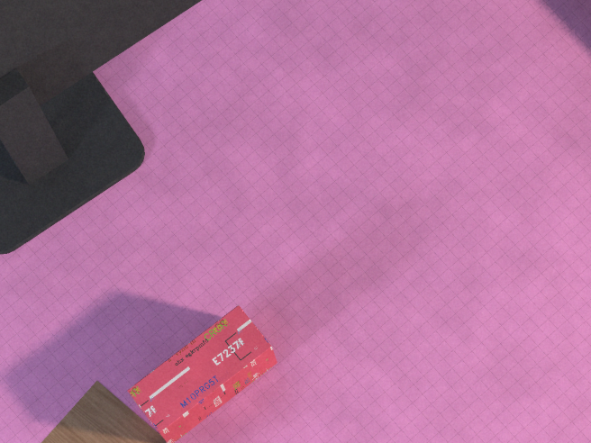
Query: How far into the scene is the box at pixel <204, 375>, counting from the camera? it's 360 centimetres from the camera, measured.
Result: 360 centimetres
